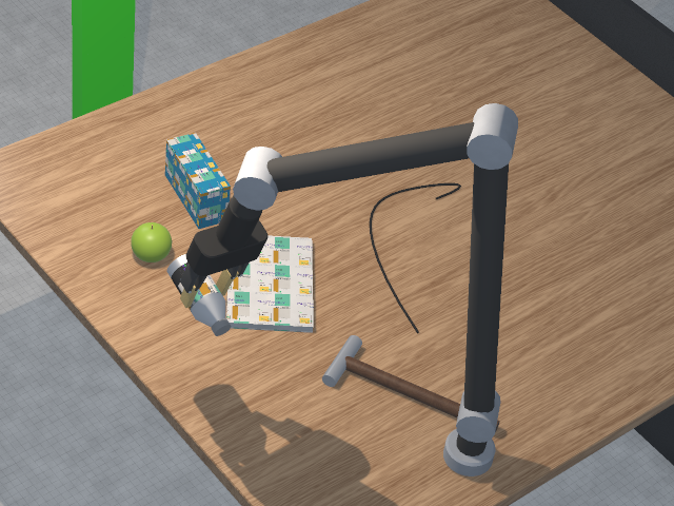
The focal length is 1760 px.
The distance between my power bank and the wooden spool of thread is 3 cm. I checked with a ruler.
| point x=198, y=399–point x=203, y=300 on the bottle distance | 27 cm |
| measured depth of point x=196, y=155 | 333 cm |
